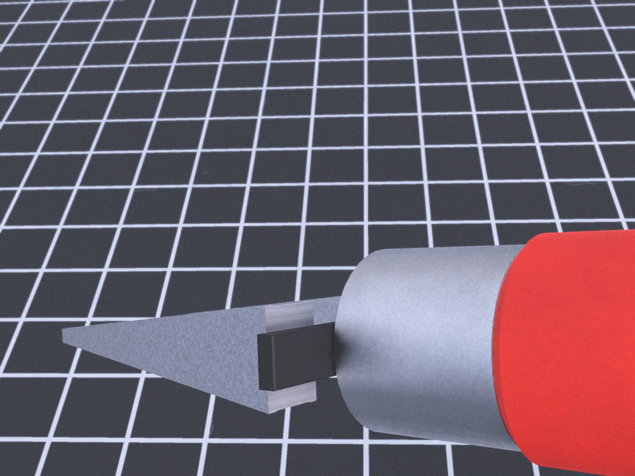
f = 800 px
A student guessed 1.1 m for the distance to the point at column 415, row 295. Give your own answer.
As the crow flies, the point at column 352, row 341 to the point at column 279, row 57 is 0.688 m.
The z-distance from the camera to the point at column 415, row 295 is 0.213 m.
